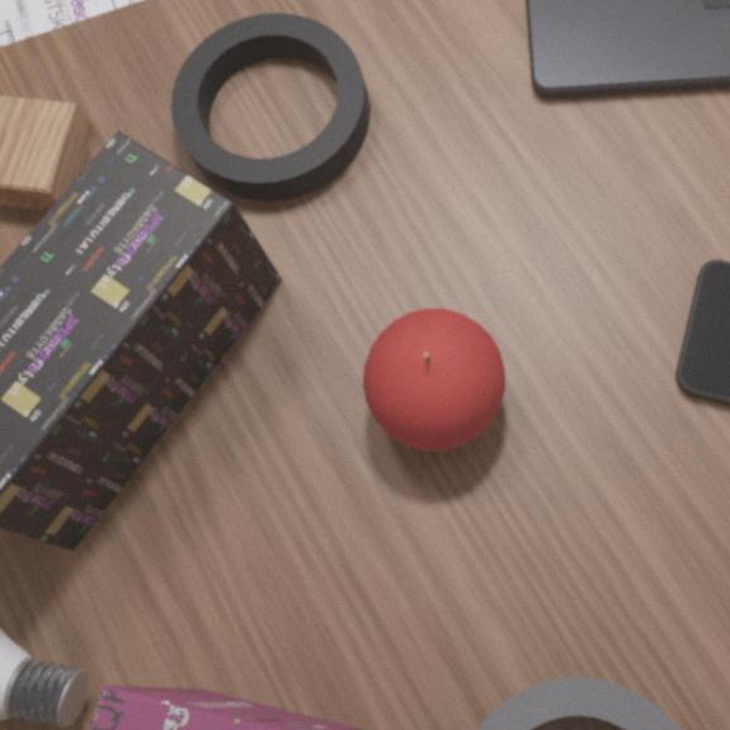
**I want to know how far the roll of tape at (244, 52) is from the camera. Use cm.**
approx. 63.1 centimeters

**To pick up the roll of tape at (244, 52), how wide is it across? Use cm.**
approx. 10.2 centimeters

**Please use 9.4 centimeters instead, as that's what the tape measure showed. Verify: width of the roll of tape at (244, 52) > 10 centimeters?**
no

